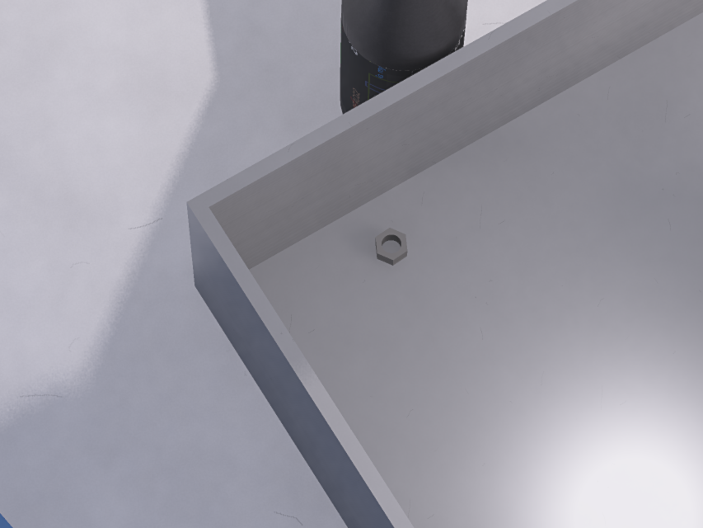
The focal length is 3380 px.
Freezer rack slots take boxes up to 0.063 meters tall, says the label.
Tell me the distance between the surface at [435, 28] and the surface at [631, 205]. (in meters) 0.18 meters.
